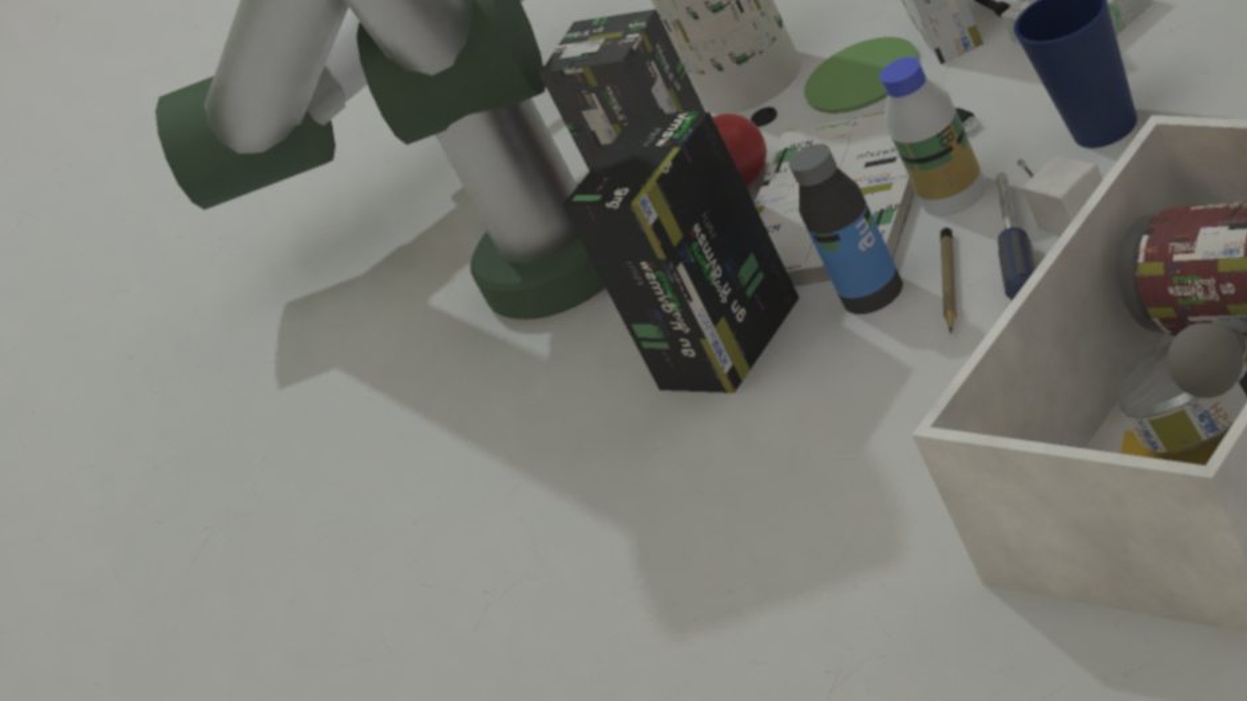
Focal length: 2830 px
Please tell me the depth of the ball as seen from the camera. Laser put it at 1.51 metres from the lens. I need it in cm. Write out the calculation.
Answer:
Depth = 151.0 cm (given)
Answer: 151.0 cm
